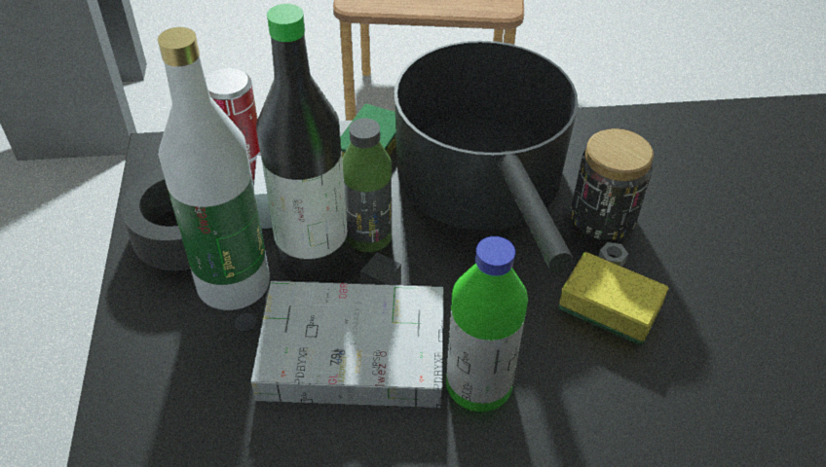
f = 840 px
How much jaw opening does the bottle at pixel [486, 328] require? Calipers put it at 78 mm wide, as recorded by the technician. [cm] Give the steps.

Actual size ≈ 7.8 cm (your figure)
So the width is 7.8 cm.
